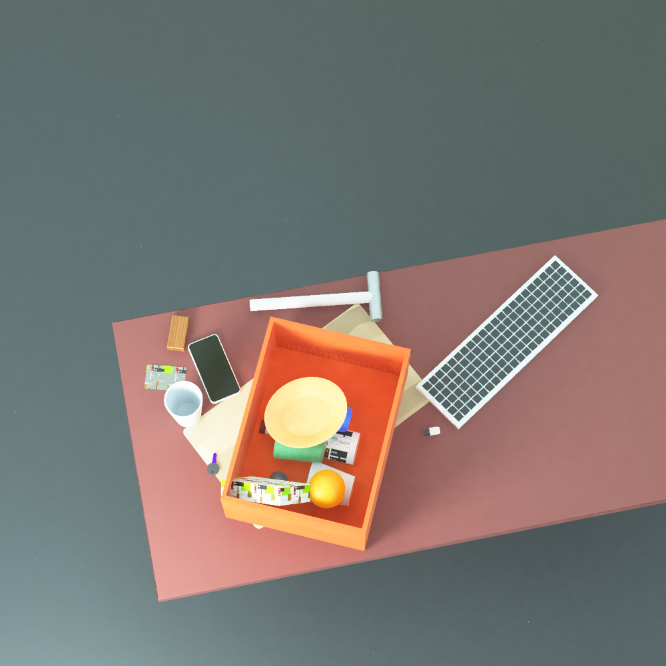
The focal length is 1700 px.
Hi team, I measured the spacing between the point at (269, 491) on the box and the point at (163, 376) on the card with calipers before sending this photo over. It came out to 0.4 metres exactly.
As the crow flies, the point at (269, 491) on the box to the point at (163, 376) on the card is 0.4 metres.
